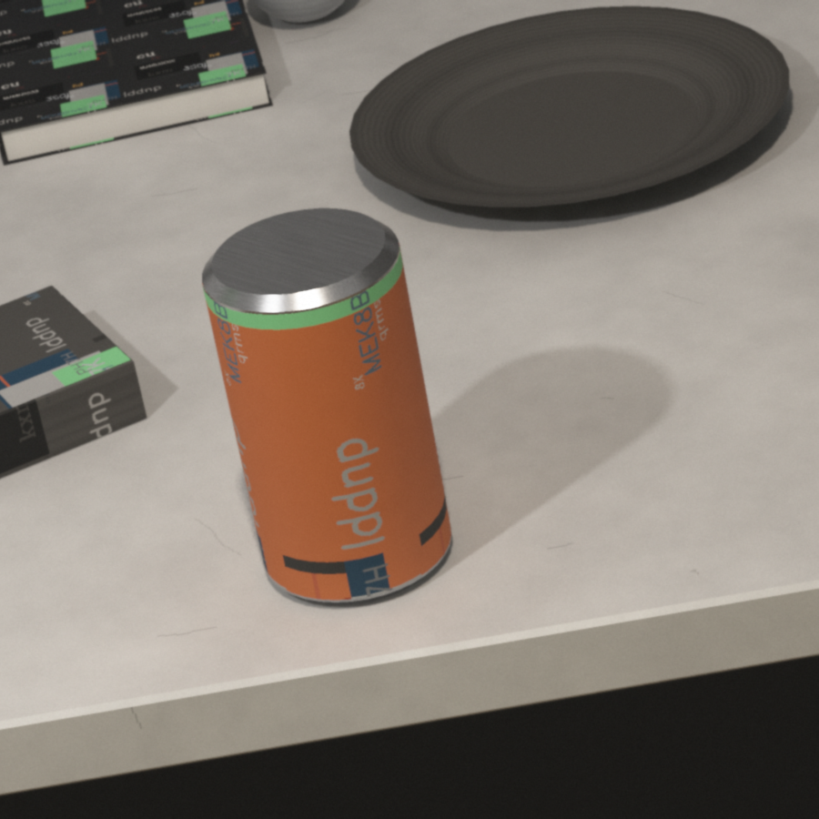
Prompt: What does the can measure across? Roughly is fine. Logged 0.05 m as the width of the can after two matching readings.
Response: 0.05 m.

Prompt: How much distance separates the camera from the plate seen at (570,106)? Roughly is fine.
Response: 1.02 m.

